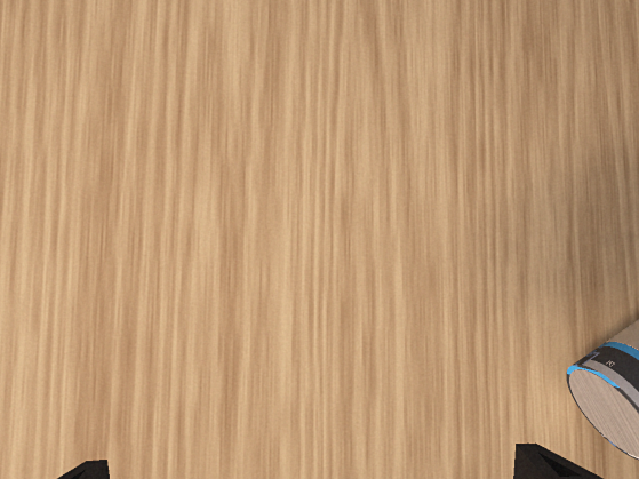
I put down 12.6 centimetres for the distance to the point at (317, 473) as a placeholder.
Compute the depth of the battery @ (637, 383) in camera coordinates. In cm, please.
14.7 centimetres

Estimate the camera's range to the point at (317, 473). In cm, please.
15.9 centimetres

